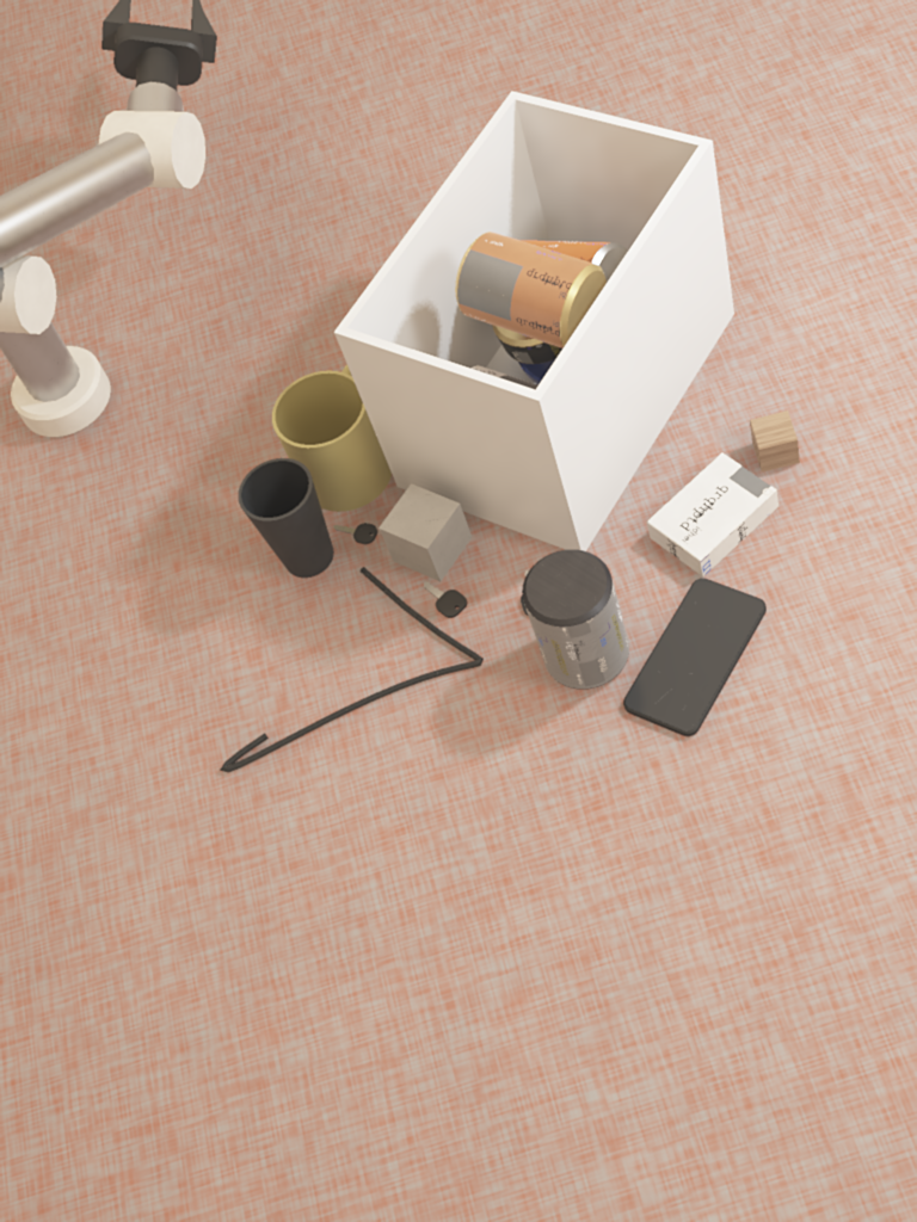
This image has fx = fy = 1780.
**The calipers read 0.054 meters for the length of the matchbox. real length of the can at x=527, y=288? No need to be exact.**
Estimated 0.1 meters.

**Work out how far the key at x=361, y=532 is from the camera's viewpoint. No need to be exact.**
It's roughly 1.6 meters from the lens.

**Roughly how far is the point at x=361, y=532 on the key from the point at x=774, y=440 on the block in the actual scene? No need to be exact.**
Just about 0.4 meters.

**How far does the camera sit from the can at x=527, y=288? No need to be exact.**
Somewhere near 1.5 meters.

